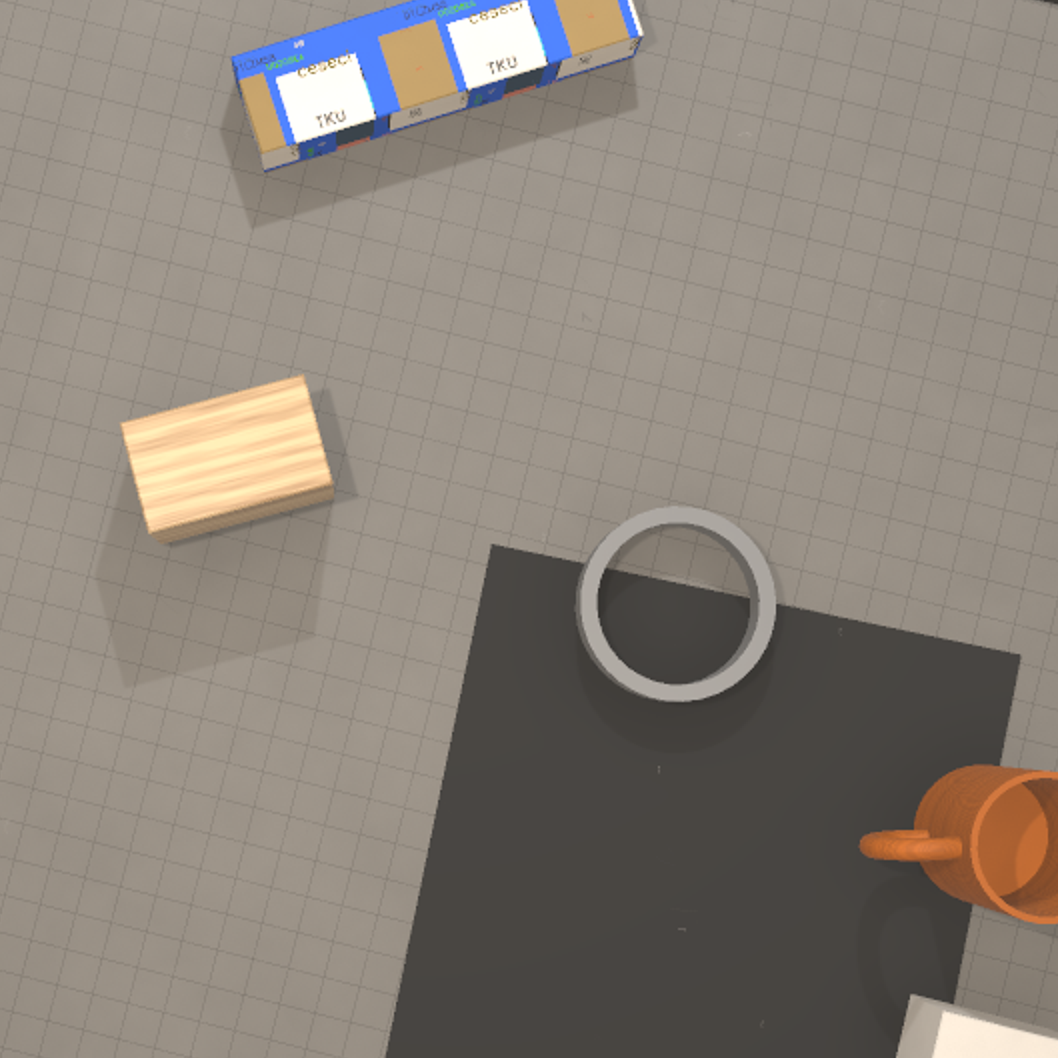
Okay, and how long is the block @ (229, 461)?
~3.3 inches.
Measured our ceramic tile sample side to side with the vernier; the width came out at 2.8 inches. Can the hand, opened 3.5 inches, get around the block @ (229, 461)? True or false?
True.
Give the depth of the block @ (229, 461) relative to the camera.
~39.5 inches.
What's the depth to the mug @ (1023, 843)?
~41.6 inches.
